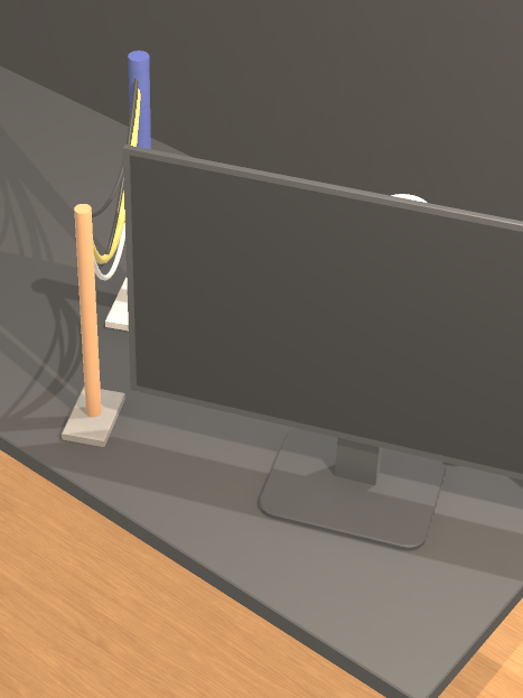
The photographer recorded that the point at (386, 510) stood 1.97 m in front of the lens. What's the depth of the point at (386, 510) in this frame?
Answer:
That's 1.97 m.
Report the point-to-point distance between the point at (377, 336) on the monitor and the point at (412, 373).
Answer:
It comes to 0.07 m.
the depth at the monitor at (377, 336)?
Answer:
The camera is 1.83 m from the monitor at (377, 336).
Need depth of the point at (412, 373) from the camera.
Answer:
The depth is 1.85 m.
